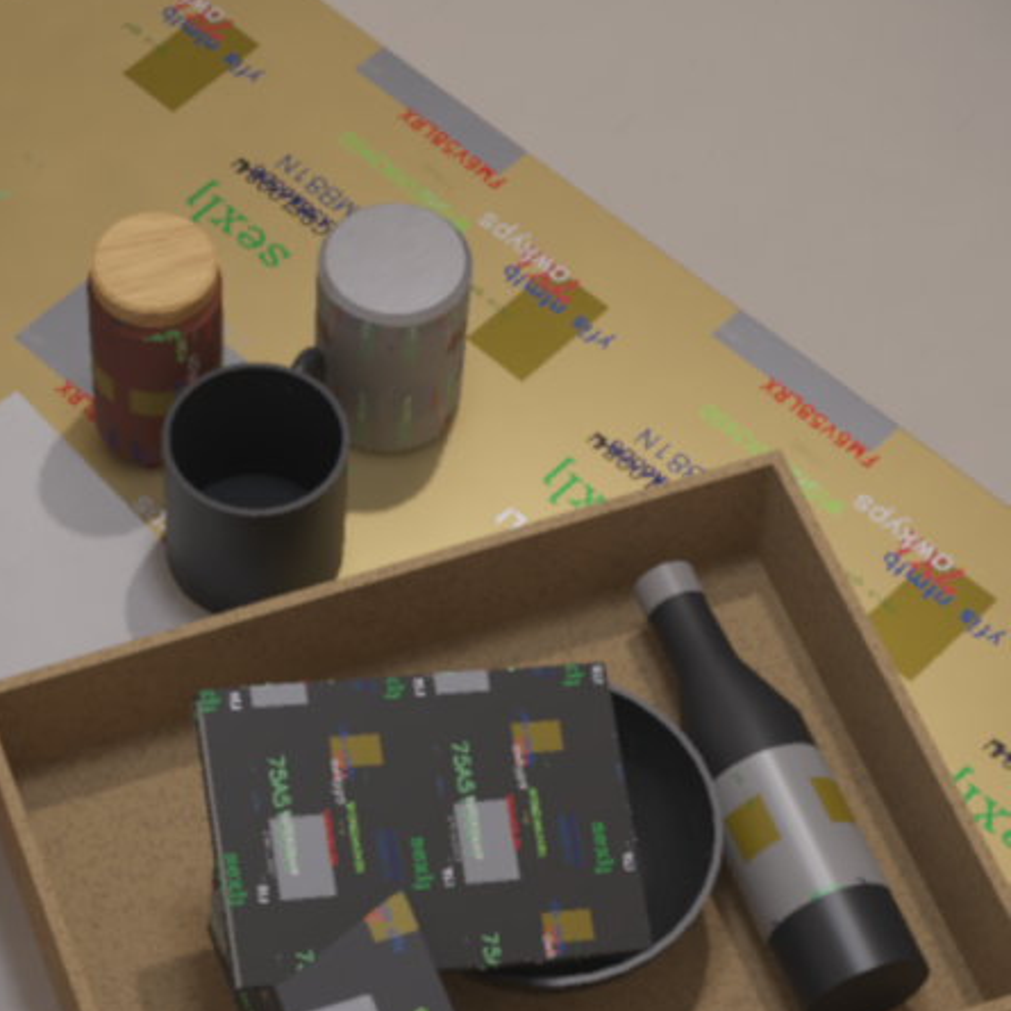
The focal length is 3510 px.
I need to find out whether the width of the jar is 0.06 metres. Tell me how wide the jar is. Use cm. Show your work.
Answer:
Distance from the camera ≈ 166.5 cm
Opposite edges: (89, 338), (221, 338)
Size in pixels = 221 − 89 = 132 px
Physical size = distance from the camera × size in pixels / focal length = 166.5 × 132 / 3510 = 6.3 cm
